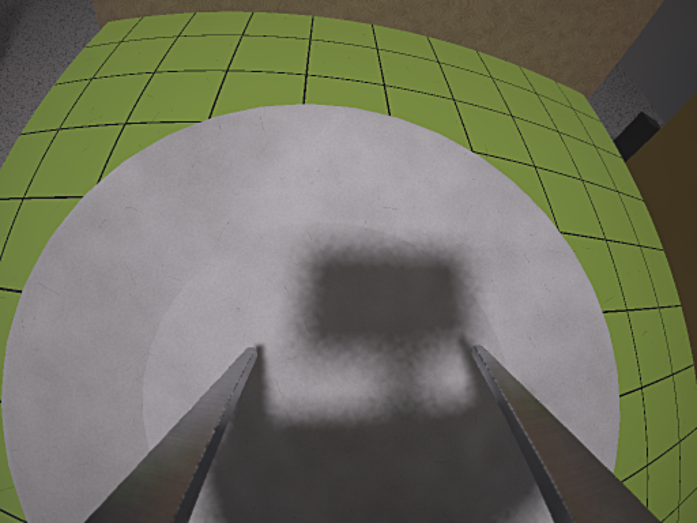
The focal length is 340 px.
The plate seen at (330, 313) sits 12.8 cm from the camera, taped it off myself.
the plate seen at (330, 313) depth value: 12.8 cm
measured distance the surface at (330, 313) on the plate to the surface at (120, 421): 9 cm
